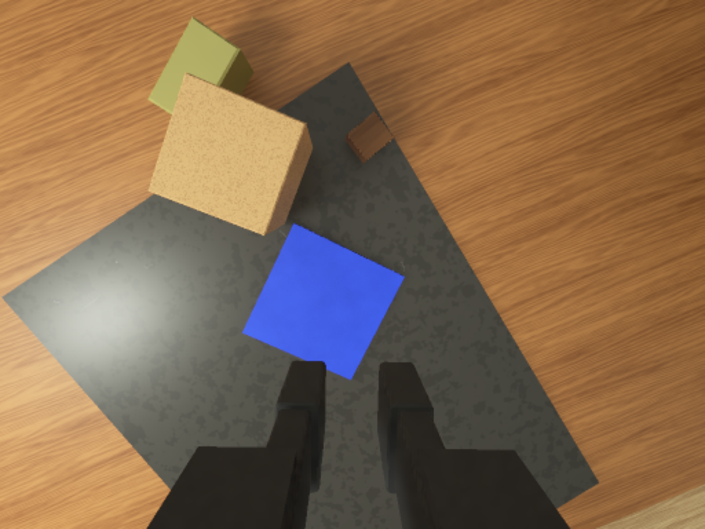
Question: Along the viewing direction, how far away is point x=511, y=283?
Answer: Roughly 31.3 cm from the viewpoint.

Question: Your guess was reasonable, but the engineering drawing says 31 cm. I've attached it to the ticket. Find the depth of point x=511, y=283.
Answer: 31 cm.

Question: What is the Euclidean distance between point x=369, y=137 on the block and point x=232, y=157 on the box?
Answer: Straight line: 10.5 cm.

